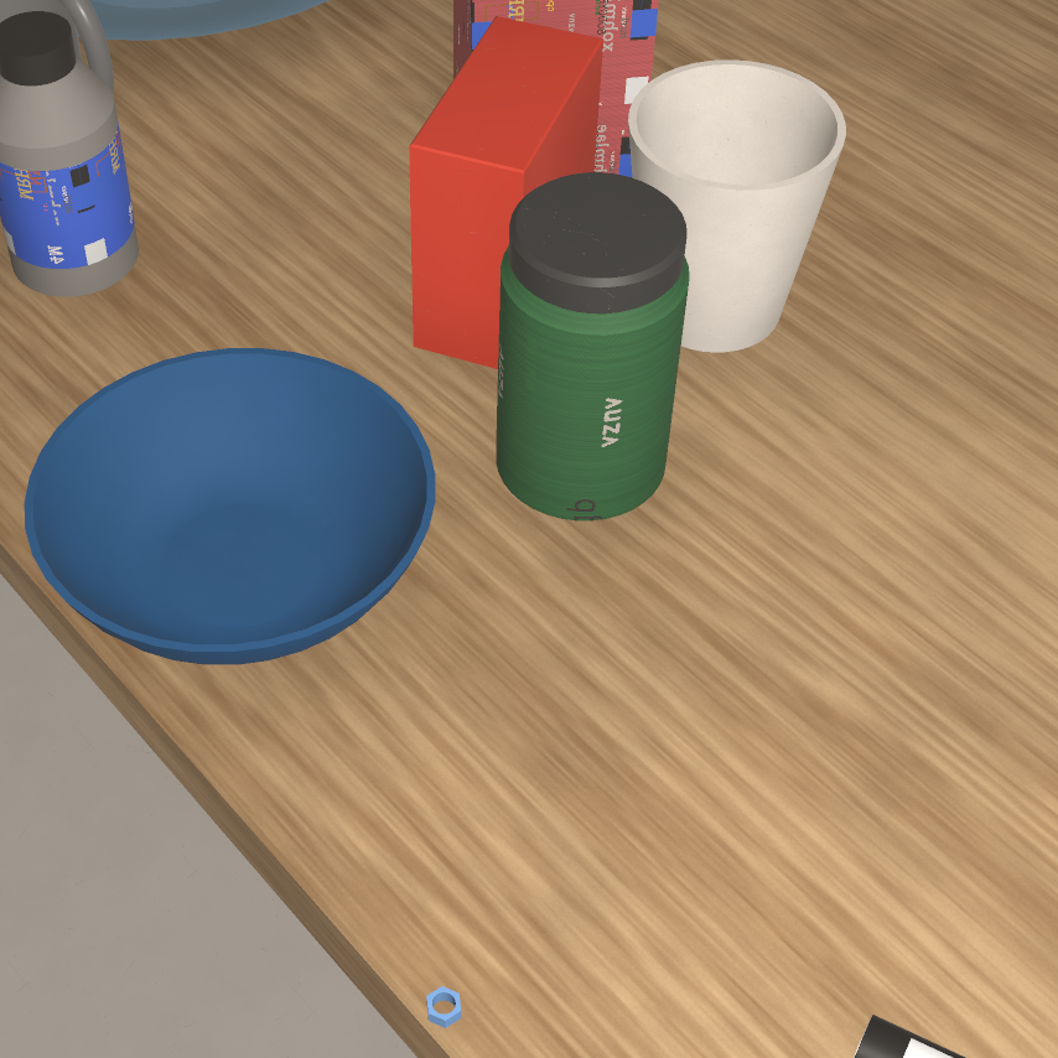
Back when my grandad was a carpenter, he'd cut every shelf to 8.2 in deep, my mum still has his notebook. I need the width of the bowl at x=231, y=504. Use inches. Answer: 5.5 in
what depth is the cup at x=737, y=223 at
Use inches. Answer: 26.2 in
